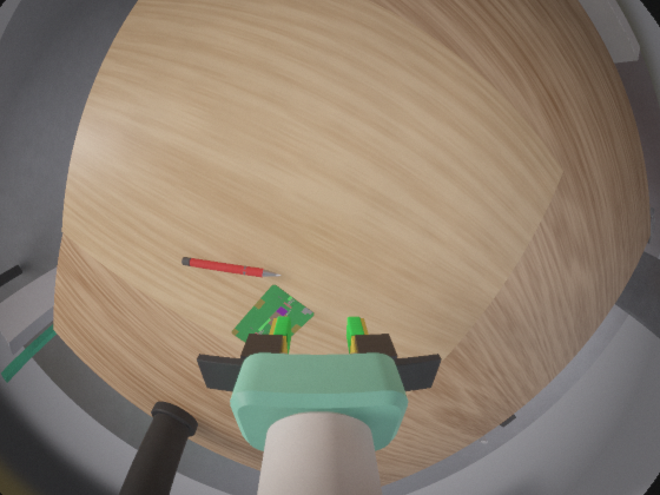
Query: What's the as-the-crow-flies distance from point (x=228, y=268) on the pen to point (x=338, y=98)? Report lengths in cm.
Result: 18.3
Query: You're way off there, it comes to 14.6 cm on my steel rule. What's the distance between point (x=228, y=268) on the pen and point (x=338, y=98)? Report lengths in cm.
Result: 14.6
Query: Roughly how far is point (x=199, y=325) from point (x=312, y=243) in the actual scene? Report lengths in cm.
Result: 13.4
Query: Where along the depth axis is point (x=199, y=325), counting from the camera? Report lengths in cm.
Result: 20.4
